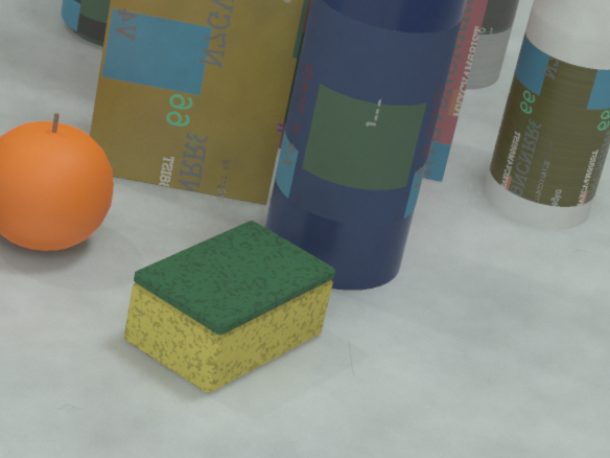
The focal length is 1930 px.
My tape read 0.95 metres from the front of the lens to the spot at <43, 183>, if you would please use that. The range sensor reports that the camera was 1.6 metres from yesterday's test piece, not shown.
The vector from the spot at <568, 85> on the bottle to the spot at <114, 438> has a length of 0.35 metres.
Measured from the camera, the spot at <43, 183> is 0.95 metres away.
